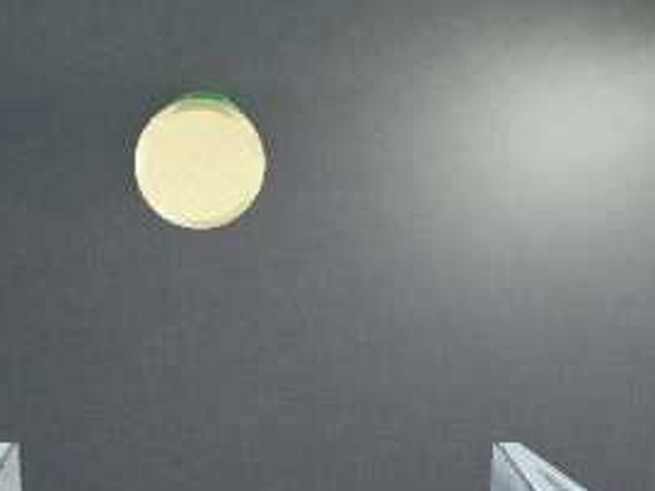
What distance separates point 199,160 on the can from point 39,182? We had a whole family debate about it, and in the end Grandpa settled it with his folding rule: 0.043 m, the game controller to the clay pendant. The Euclidean distance from point 199,160 on the can to point 39,182 measures 0.166 m.
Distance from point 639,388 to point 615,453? Going straight from point 615,453 to point 639,388 covers 0.044 m.
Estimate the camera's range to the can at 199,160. The camera is separated from the can at 199,160 by 0.318 m.
